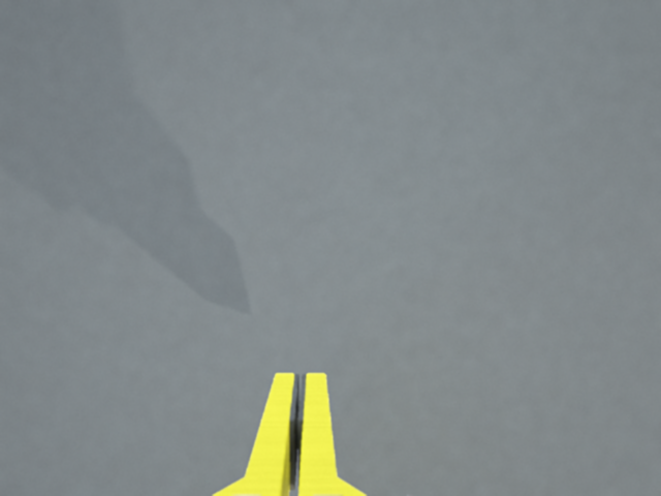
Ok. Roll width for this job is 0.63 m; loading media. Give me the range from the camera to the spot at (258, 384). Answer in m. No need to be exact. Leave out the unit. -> 0.17
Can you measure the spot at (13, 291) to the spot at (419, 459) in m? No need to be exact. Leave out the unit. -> 0.2
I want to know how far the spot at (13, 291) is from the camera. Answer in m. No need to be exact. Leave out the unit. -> 0.21
